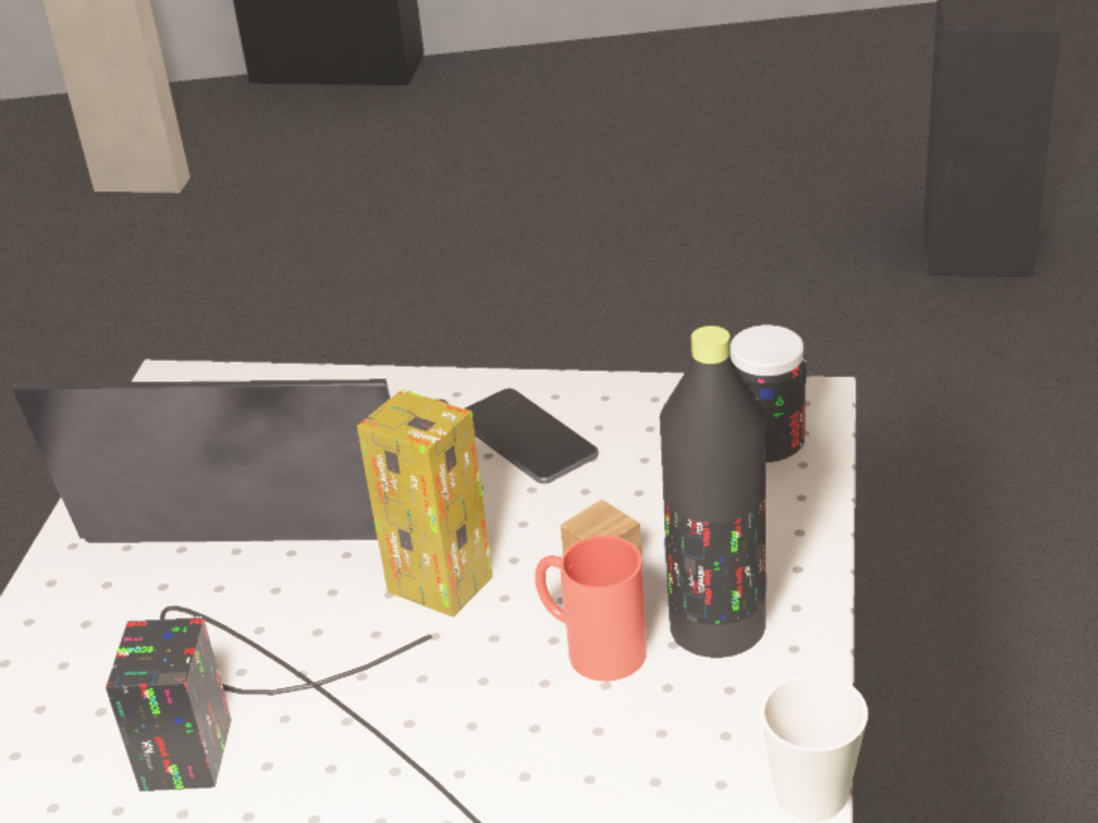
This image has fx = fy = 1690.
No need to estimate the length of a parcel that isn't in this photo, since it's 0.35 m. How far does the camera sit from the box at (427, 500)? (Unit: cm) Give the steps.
True size ≈ 20.8 cm
Edges: (411, 393), (439, 612)
Size in pixels = √((439 − 411)² + (612 − 393)²) = 221 px
Depth = focal length × true size ÷ size in pixels = 1690 × 20.8 ÷ 221 = 159.1 cm
